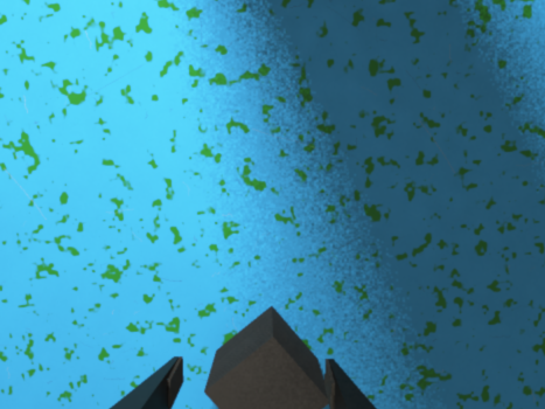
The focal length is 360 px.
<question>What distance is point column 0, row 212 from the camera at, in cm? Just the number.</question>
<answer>20</answer>
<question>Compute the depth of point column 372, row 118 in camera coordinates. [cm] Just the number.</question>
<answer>20</answer>
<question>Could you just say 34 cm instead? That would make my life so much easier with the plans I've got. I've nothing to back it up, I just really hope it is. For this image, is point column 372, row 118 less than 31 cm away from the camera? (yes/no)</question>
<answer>Yes</answer>
